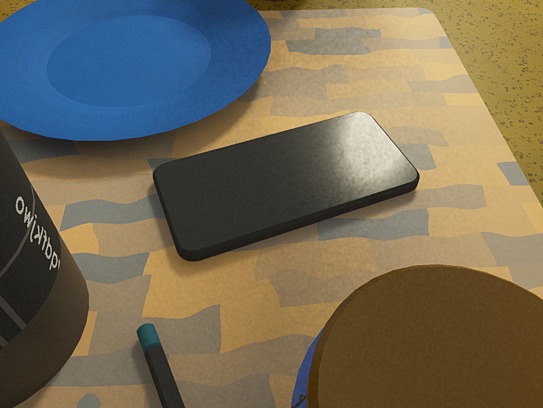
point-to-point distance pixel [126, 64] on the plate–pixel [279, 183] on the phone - 16 centimetres
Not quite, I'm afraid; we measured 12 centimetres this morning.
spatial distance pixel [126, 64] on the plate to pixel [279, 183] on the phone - 12 centimetres
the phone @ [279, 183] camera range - 19 centimetres
